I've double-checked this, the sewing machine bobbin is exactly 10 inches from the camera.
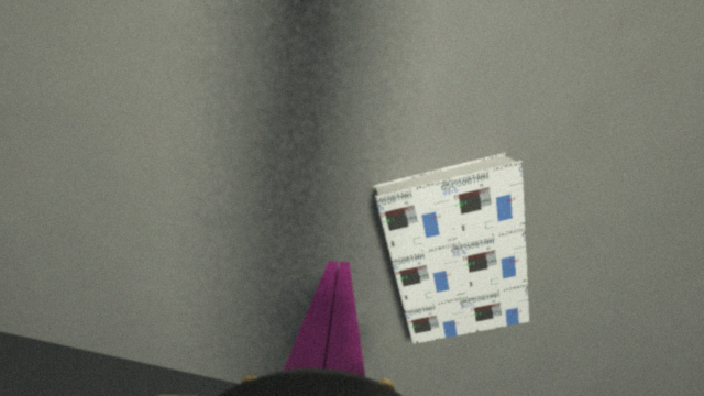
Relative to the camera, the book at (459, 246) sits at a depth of 10 inches.
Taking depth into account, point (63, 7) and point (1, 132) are 5 inches apart.
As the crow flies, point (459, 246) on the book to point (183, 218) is 10 inches.
